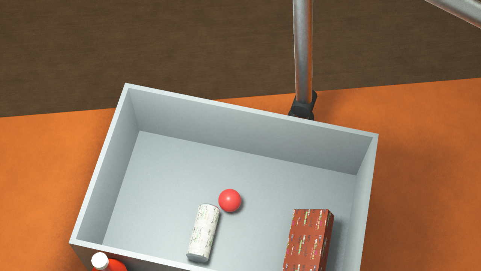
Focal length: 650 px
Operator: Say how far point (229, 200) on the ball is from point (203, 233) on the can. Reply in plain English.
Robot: The Euclidean distance from point (229, 200) on the ball to point (203, 233) on the can measures 0.1 meters.
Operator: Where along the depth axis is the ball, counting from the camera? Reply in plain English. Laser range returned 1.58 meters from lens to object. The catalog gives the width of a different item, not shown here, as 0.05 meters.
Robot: The distance from the camera to the ball is 1.58 meters.
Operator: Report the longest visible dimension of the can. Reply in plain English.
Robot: The longest visible dimension of the can is 0.14 meters.
